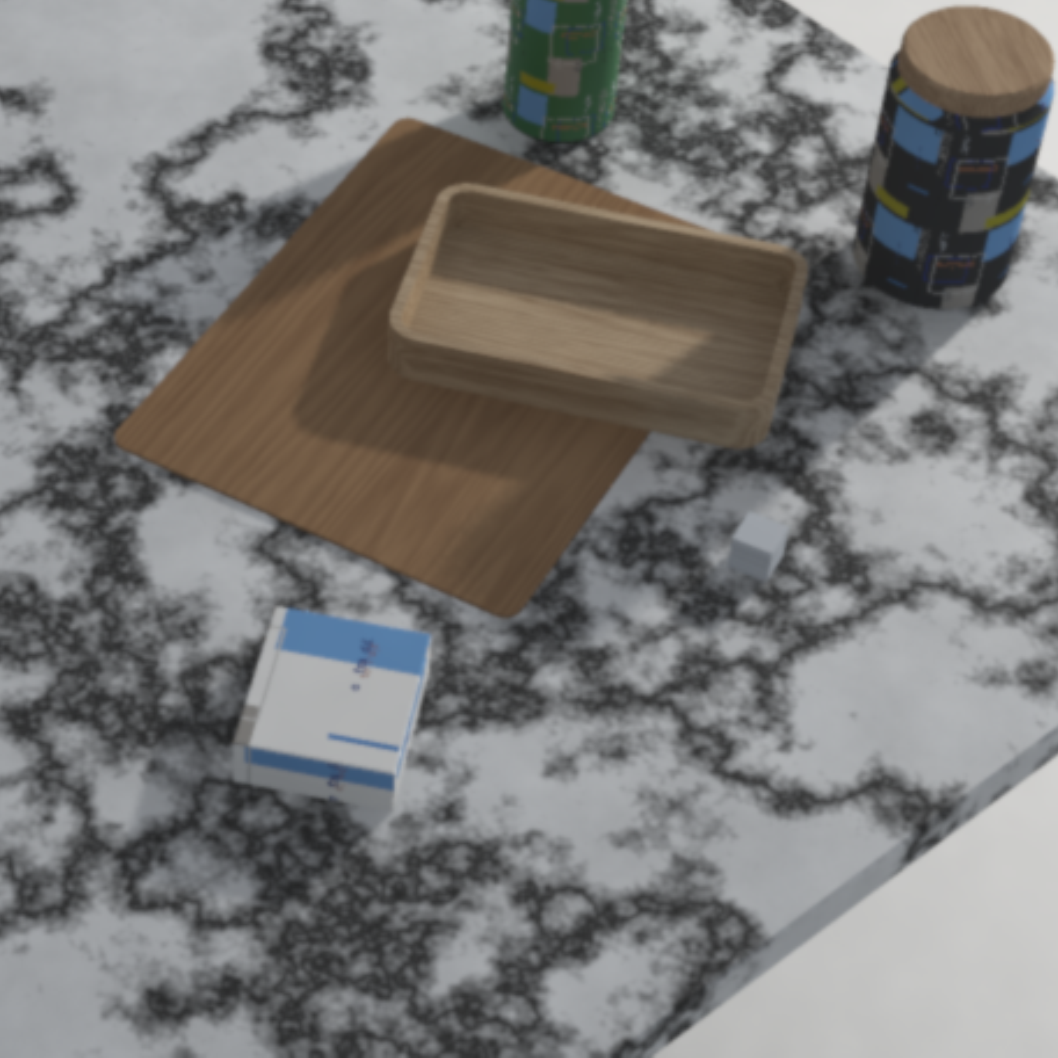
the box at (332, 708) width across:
8 centimetres
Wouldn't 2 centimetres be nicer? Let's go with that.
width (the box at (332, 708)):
8 centimetres
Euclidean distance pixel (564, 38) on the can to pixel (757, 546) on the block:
35 centimetres
